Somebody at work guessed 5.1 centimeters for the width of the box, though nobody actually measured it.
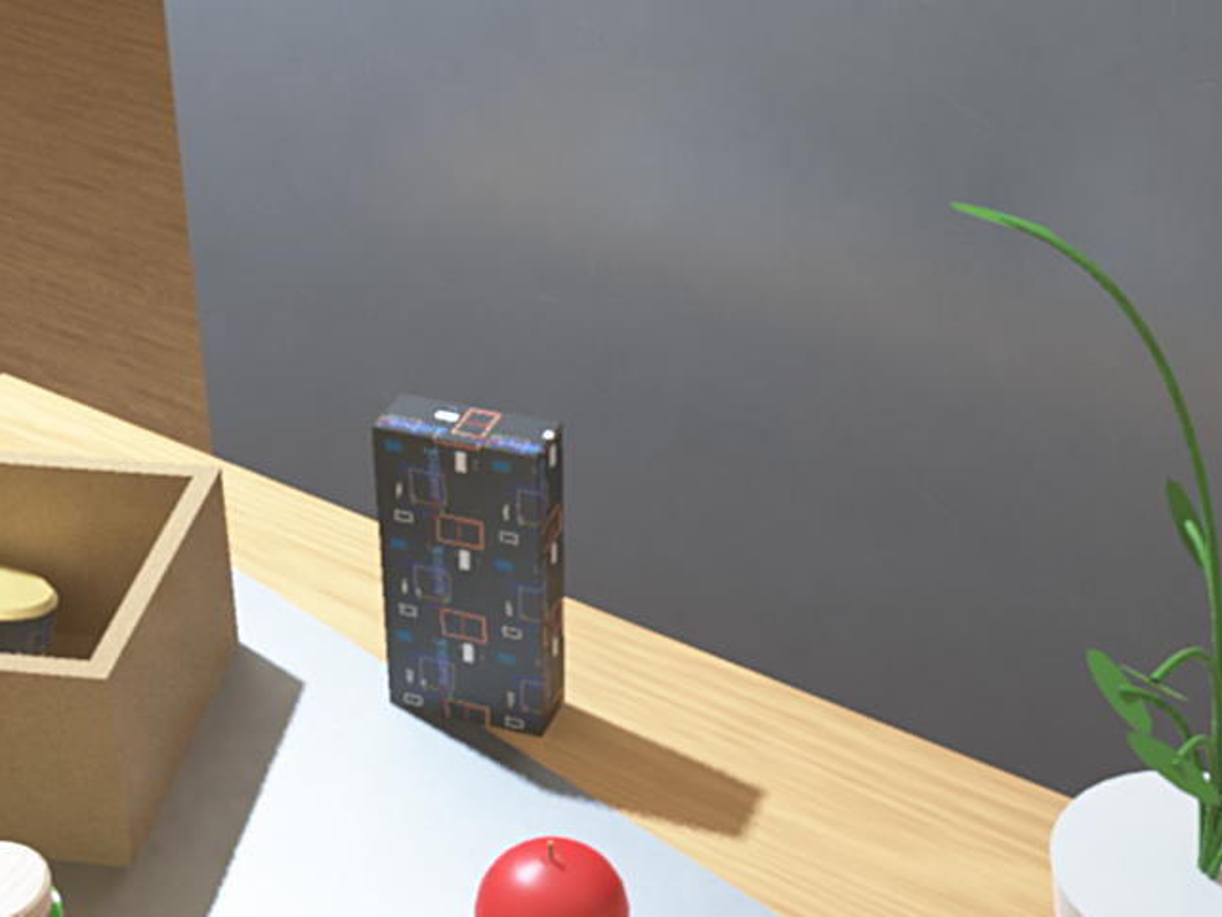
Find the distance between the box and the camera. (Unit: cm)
It's 114.4 centimeters away.

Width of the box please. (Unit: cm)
Something like 10 centimeters.

